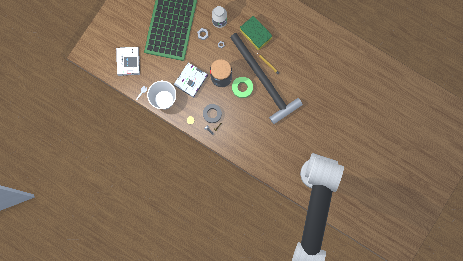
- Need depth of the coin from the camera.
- approx. 8.5ft
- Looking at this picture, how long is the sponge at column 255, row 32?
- approx. 0.3ft
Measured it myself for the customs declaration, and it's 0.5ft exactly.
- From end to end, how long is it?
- 0.5ft
